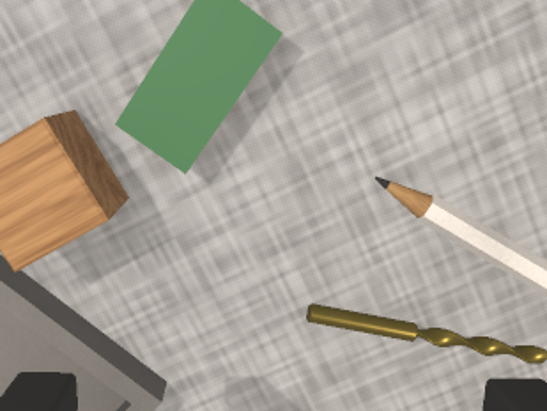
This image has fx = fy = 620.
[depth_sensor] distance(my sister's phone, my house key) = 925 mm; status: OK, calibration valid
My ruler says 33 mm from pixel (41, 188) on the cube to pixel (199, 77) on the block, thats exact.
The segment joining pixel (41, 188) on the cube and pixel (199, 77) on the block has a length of 33 mm.
